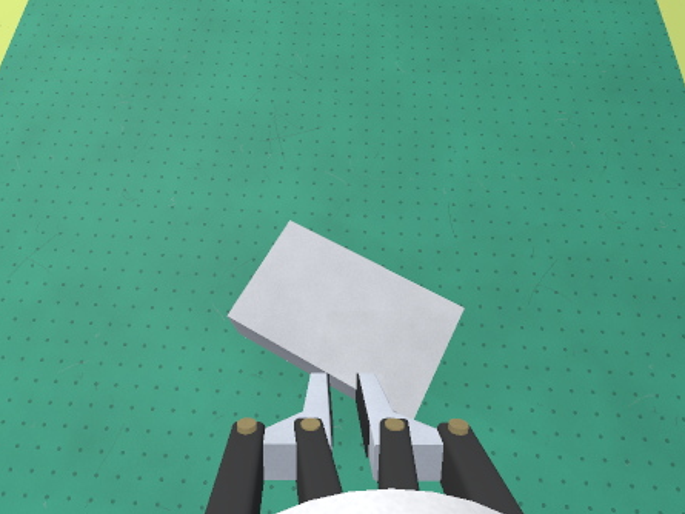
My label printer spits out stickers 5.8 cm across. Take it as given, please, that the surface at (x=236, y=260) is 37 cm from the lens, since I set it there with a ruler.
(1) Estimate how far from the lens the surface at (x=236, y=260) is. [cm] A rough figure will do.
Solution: 37 cm
